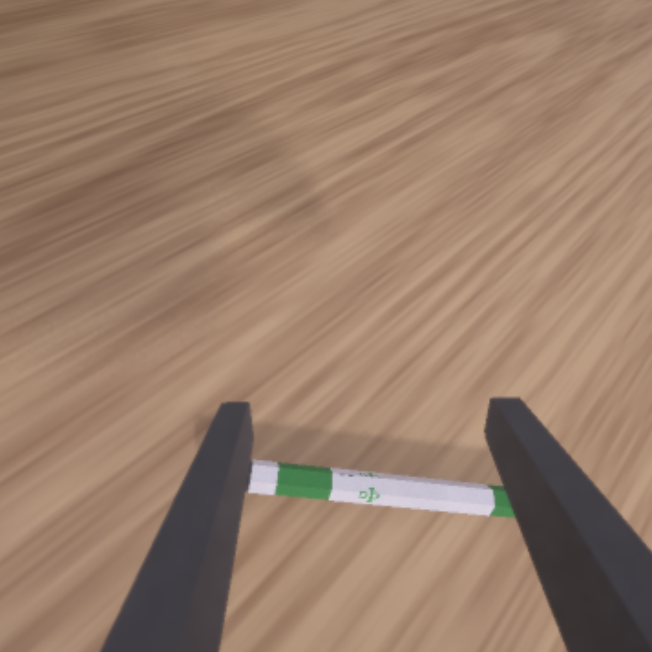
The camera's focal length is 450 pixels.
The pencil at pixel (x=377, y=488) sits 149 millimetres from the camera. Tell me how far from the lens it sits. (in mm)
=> 149 millimeters.
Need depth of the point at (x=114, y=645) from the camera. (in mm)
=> 60 millimeters.
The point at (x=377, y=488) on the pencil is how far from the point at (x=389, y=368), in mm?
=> 50 millimeters.
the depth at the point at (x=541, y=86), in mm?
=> 318 millimeters.
